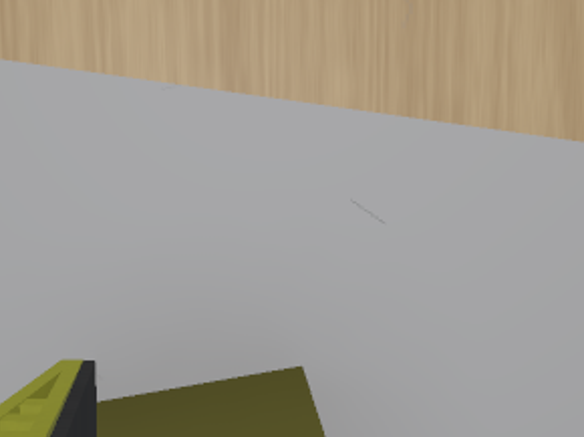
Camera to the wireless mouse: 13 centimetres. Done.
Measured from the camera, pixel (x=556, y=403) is 19.9 centimetres away.
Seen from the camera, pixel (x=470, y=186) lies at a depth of 19 centimetres.
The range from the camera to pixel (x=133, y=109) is 18.2 centimetres.
